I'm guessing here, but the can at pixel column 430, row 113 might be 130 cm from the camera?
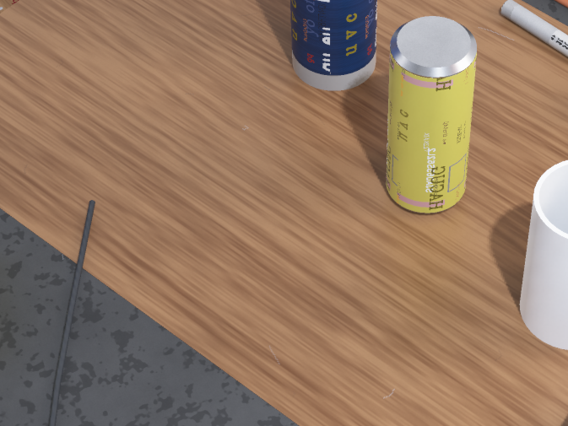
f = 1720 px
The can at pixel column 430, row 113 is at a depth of 105.2 cm.
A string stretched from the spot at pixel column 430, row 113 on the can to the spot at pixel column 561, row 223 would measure 10.7 cm.
